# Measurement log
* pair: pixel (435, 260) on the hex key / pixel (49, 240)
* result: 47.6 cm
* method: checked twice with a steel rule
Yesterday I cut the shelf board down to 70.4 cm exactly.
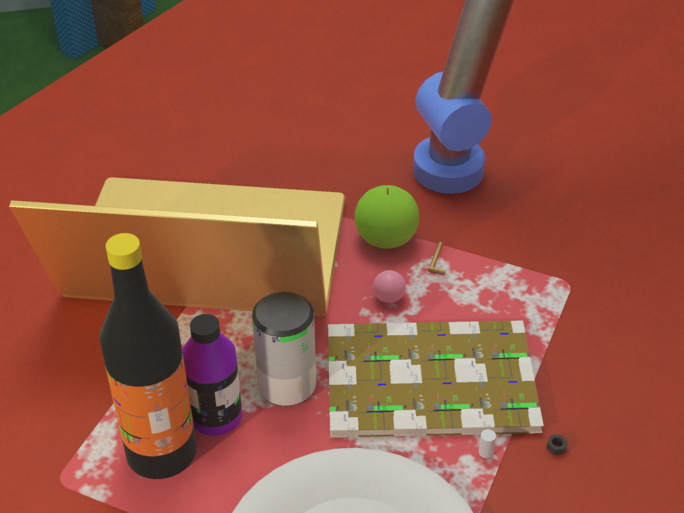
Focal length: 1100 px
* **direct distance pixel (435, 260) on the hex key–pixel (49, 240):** 47.6 cm
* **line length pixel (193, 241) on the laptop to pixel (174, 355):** 18.1 cm
